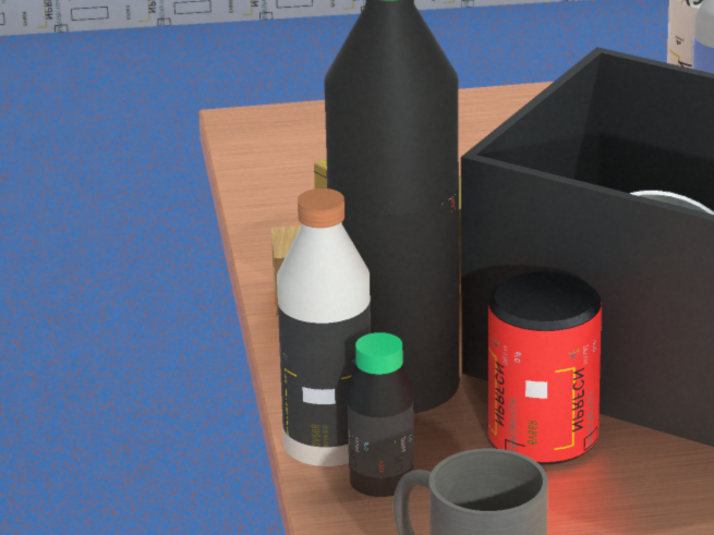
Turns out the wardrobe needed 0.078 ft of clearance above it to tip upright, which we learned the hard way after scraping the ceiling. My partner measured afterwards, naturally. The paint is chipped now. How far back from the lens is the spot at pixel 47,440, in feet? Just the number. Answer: 11.1
